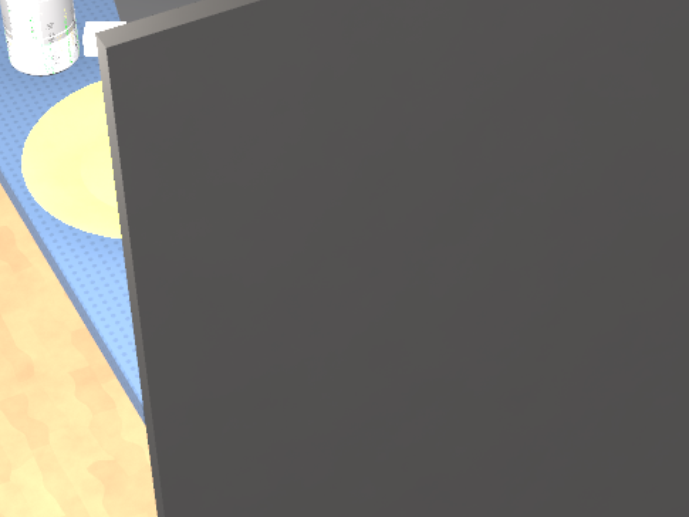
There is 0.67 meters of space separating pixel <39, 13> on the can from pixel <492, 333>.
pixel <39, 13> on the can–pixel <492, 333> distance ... 0.67 meters
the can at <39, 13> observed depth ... 2.15 meters
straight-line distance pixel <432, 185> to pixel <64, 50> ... 0.65 meters
